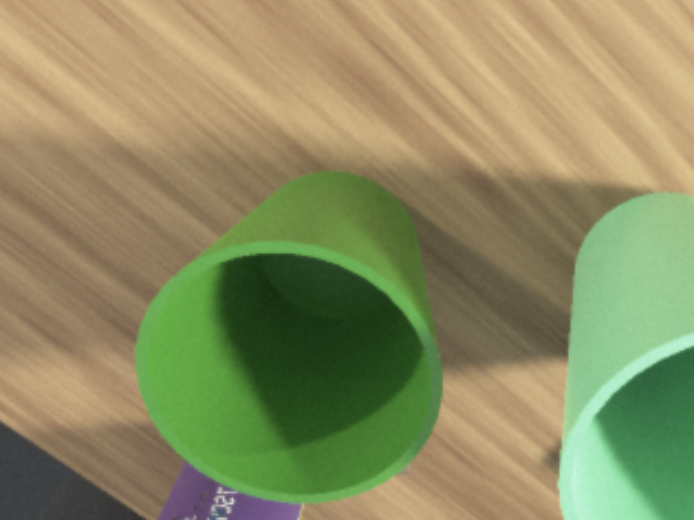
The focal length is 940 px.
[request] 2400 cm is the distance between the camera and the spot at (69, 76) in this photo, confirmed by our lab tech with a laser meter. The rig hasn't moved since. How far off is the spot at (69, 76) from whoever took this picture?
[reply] 2400 cm can't be right. It looks like about 30.8 cm.
